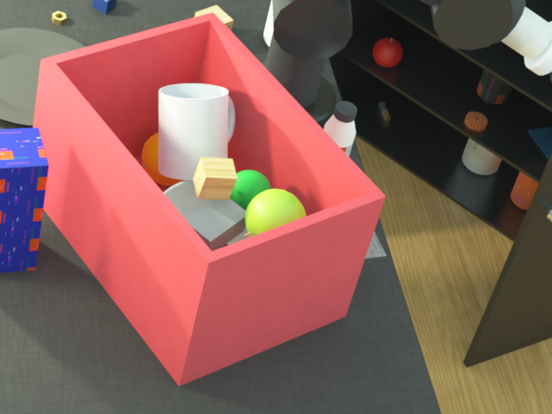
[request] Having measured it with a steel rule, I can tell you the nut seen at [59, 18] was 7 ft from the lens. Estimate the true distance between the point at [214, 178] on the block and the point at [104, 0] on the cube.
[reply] 1.7 ft.
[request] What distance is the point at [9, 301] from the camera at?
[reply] 5.8 ft.
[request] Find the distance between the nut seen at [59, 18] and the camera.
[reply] 7 ft.
